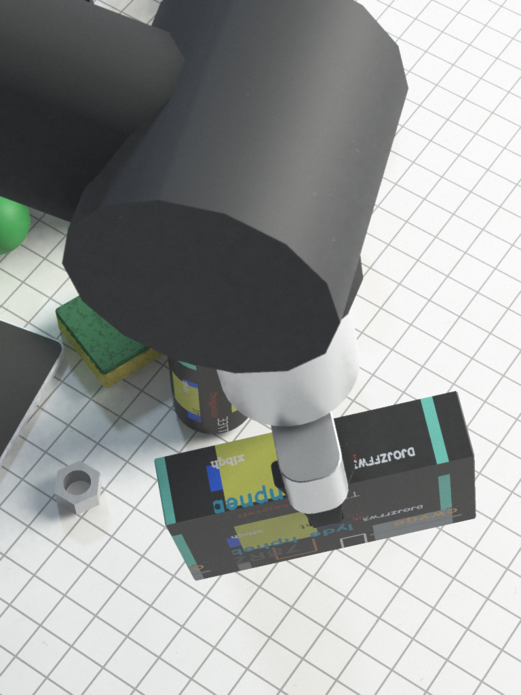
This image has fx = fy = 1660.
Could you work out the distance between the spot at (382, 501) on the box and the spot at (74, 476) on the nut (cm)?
Around 43.6 centimeters, point to point.

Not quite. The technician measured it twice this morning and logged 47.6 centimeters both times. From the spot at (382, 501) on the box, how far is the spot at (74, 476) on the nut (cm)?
47.6 centimeters, going by the figure you gave.

